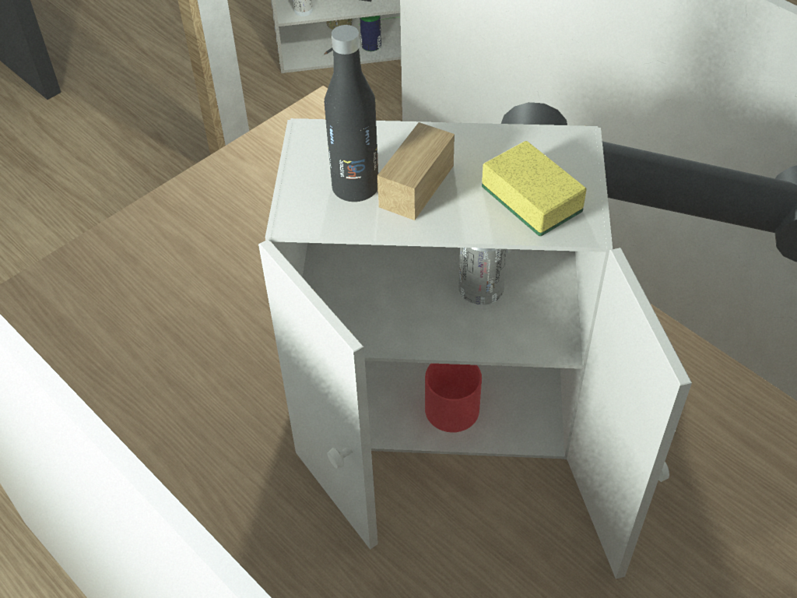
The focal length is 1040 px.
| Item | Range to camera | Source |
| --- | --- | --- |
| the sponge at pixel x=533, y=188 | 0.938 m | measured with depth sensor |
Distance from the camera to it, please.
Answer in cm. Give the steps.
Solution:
Distance from the camera ≈ 93.8 cm (as stated)
So the depth is 93.8 cm.
